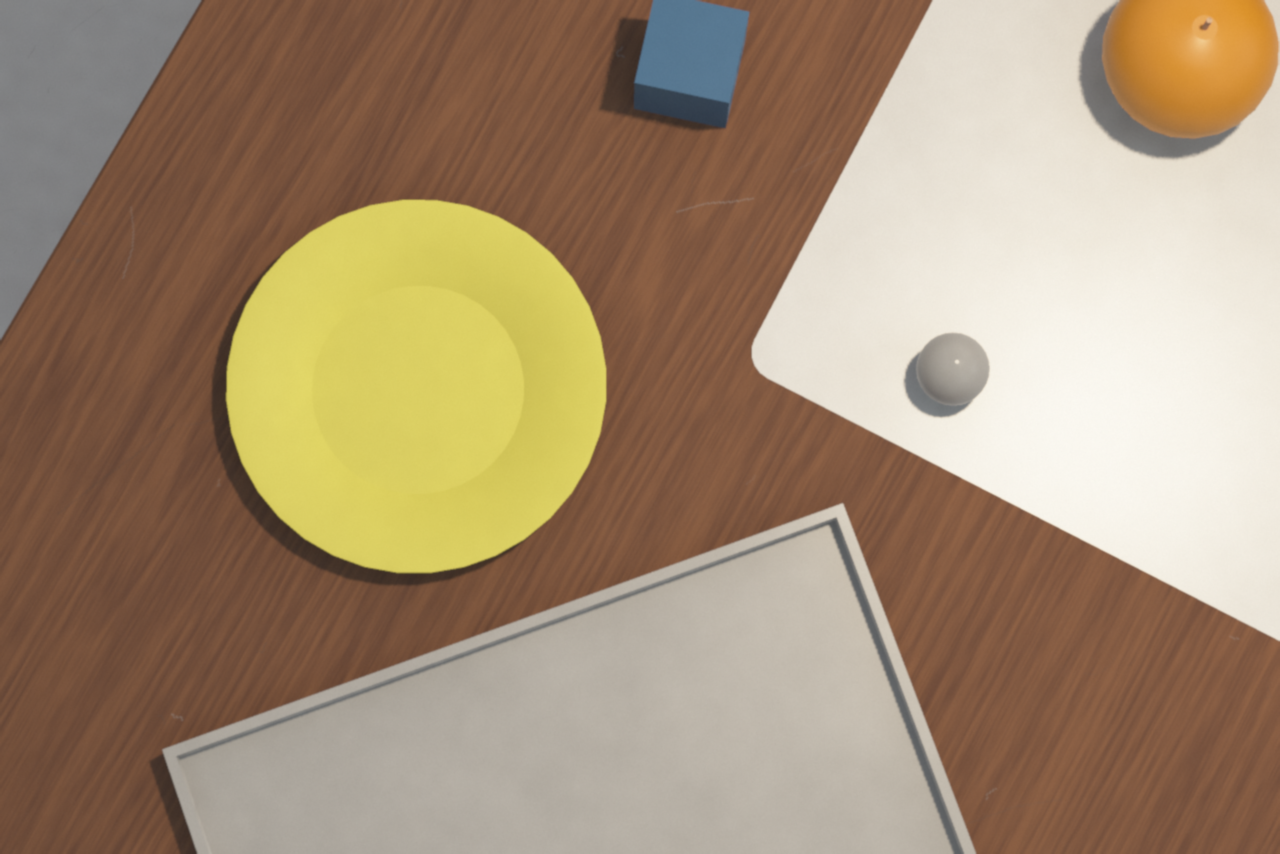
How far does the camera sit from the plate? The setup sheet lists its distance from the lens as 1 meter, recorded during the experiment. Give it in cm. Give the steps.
Depth ≈ 100.0 cm, as given
No estimate is needed, so the answer is 100.0 cm.
